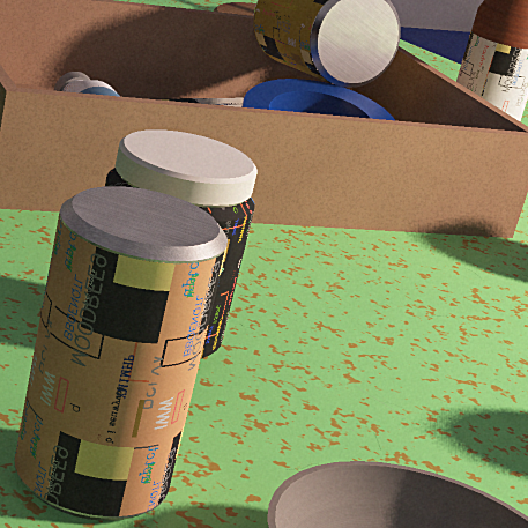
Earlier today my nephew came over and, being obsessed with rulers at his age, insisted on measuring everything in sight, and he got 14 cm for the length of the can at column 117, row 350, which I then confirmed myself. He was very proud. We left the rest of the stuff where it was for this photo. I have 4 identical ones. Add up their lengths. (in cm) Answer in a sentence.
Going by the figure you gave, it's 56 cm.
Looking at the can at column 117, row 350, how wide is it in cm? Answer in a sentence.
Measured across, the can at column 117, row 350 comes to 6.7 cm.
